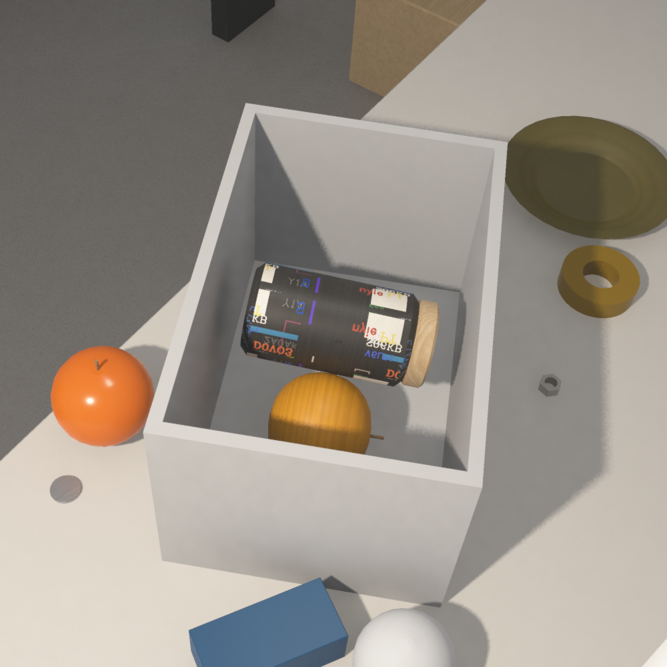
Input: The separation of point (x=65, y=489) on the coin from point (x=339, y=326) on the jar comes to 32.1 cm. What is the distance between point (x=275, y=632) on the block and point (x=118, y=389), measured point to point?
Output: It comes to 27.9 cm.
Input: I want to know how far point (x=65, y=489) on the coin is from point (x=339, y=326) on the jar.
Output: That's given as 32.1 cm.
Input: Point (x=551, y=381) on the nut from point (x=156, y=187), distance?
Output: I get 189.9 cm.
